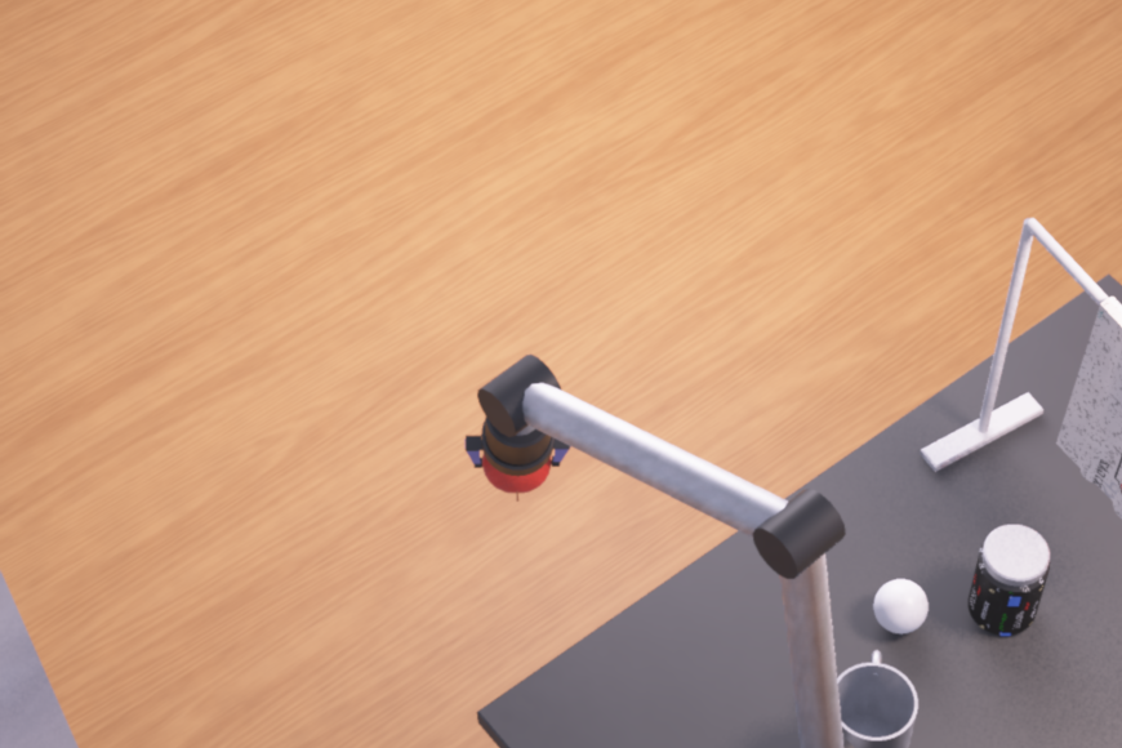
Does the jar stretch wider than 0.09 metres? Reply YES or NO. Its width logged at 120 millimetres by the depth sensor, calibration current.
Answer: YES
